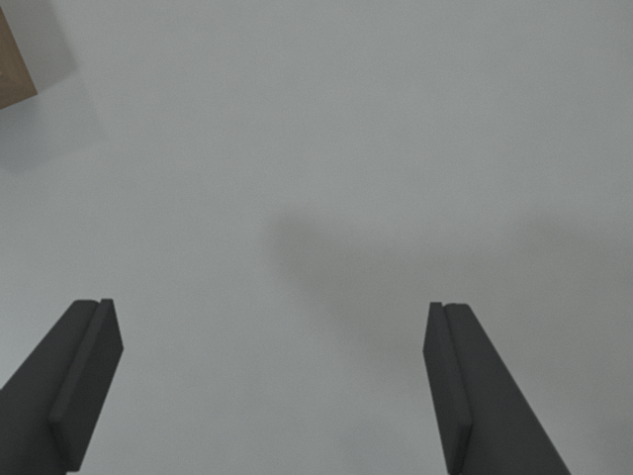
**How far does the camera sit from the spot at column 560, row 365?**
~19 centimetres.

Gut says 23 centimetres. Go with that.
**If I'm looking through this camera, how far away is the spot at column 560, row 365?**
~19 centimetres.

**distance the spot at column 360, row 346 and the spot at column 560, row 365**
~6 centimetres.

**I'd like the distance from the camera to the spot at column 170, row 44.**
~19 centimetres.

